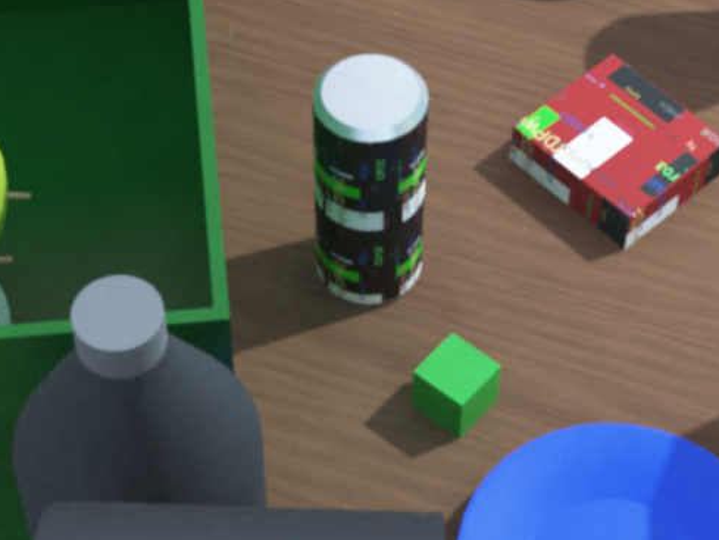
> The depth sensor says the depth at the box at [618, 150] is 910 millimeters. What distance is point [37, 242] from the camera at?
905 millimeters
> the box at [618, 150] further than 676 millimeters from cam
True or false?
True
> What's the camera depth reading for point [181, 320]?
660 millimeters
